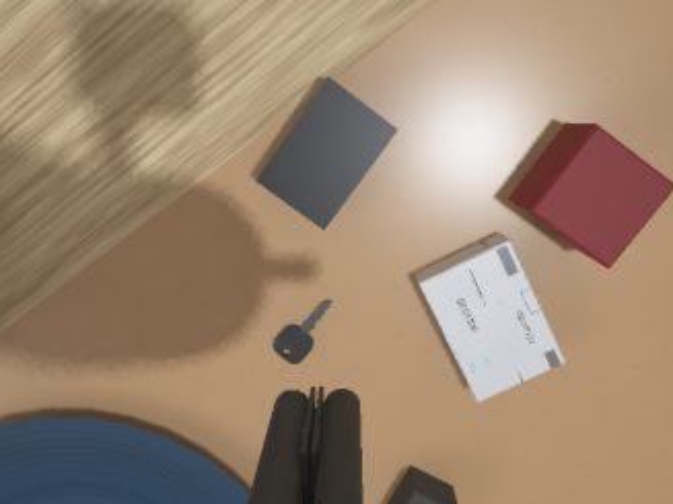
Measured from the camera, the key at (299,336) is 14 inches away.
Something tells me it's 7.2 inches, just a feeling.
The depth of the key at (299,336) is 14 inches.
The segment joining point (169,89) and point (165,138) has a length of 1 inch.
